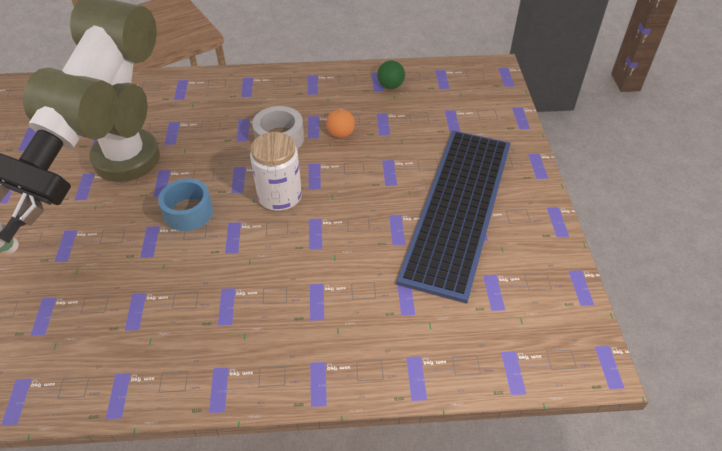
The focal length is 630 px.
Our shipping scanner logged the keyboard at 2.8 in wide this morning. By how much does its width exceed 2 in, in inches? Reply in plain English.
Going by the figure you gave, it's 0.8 in.
